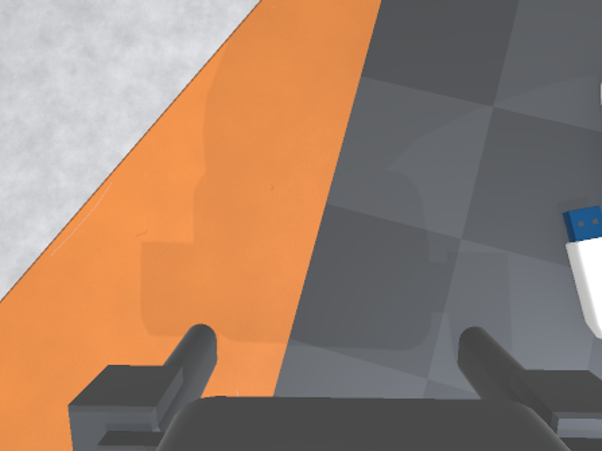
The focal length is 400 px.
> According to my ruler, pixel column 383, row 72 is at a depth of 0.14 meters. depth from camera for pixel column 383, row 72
0.14 meters
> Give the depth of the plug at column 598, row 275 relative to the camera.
around 0.119 meters
